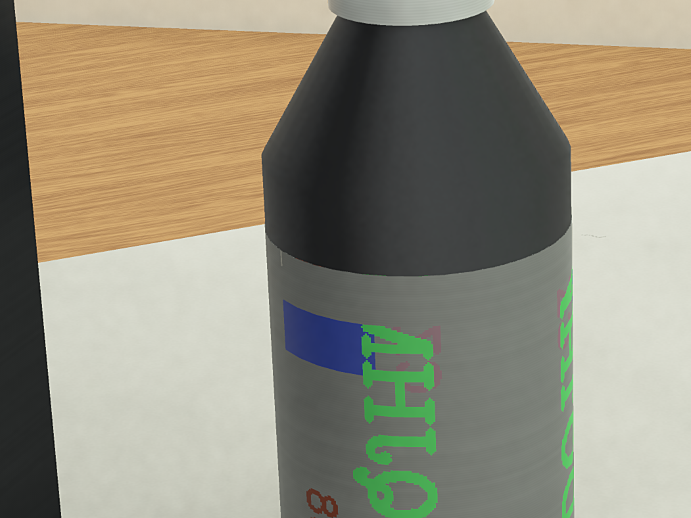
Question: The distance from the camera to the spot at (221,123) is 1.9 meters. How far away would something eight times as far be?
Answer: 15.2 meters

